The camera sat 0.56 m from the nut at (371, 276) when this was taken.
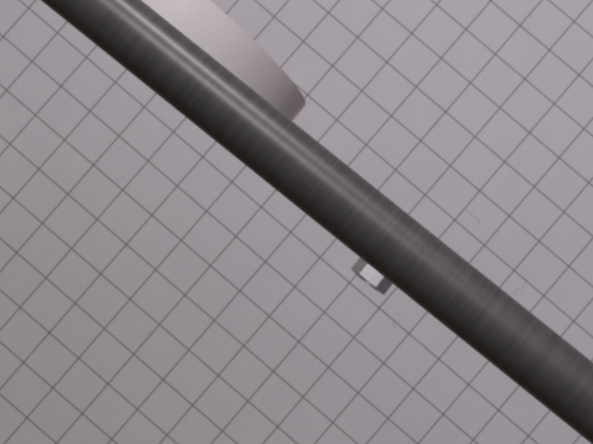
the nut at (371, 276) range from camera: 0.56 m.
